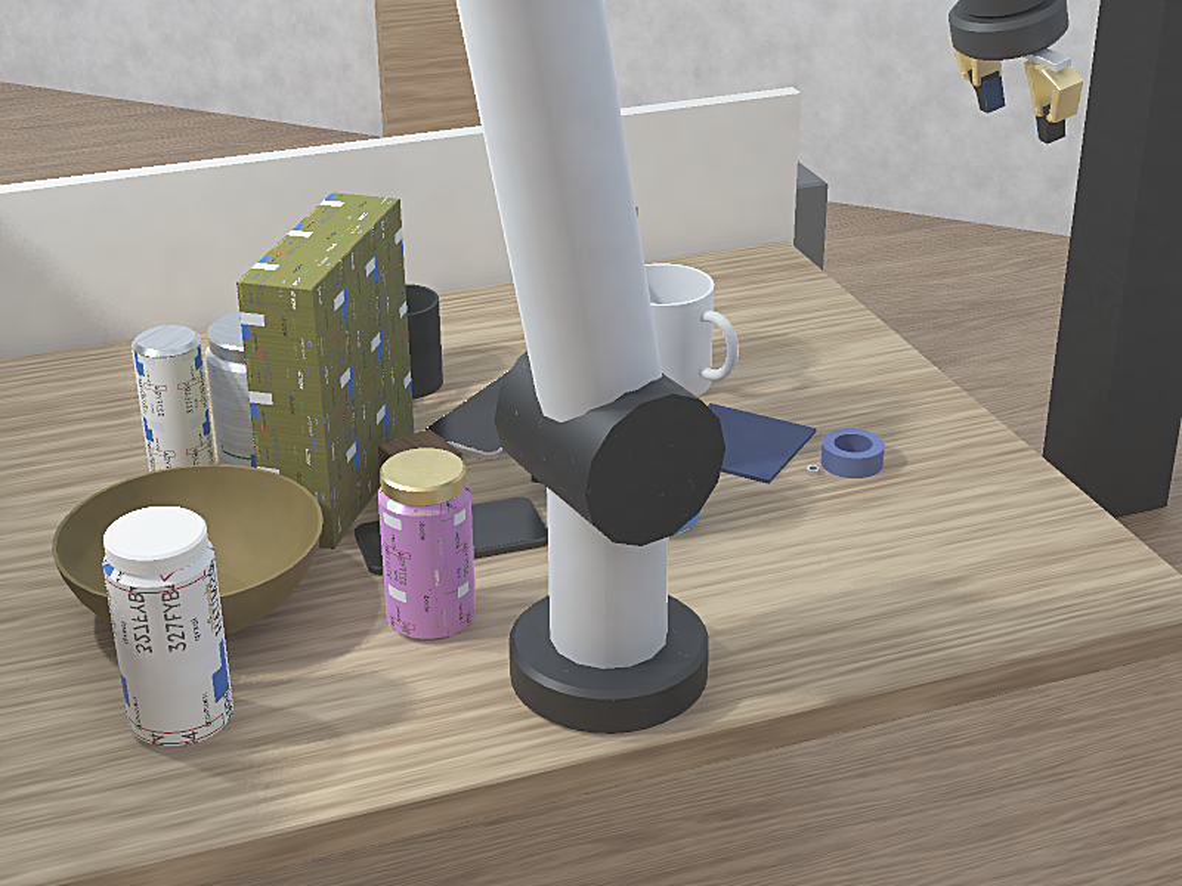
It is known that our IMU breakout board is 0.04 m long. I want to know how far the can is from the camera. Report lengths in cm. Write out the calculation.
Physical size ≈ 11.2 cm
Endpoints: (164, 325), (183, 466)
Size in the image = sqrt((183 - 164)^2 + (466 - 325)^2) = 142 px
Focal length ≈ 1850 px
Depth = focal length * physical size / size in the image = 1850 * 11.2 / 142 = 145.9 cm
